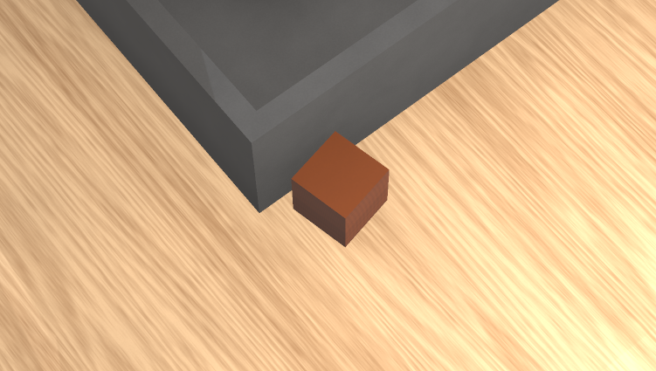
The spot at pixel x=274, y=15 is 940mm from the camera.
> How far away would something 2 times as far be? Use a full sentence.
Going by the figure you gave, it's 1880mm.
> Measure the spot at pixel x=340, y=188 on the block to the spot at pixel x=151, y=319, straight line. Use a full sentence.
The 3D distance between the spot at pixel x=340, y=188 on the block and the spot at pixel x=151, y=319 comes to 130mm.
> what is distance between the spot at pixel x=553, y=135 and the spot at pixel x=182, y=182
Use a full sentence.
Measured point to point, the spot at pixel x=553, y=135 and the spot at pixel x=182, y=182 are 223mm apart.
